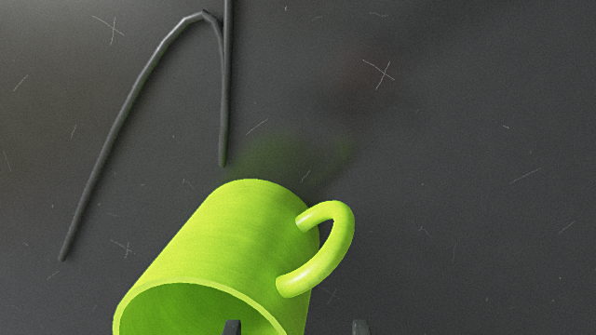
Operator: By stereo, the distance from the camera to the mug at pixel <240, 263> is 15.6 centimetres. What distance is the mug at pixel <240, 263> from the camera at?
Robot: 15.6 centimetres
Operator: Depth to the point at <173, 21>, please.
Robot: 20 centimetres
